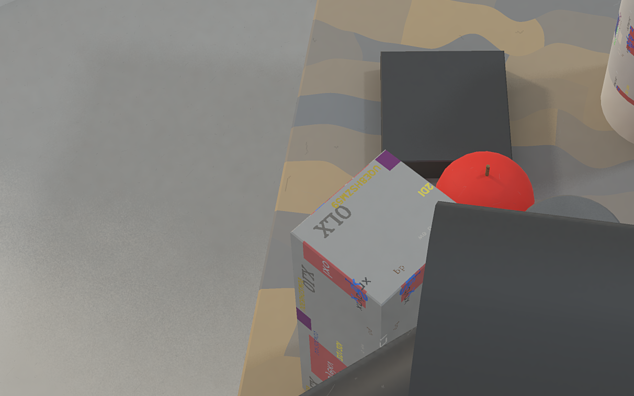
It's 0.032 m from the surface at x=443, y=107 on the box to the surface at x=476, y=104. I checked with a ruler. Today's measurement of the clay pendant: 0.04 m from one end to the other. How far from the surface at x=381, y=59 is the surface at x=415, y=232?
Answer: 0.415 m
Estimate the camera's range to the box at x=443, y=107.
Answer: 1.405 m
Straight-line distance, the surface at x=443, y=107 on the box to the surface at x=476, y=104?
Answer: 0.032 m
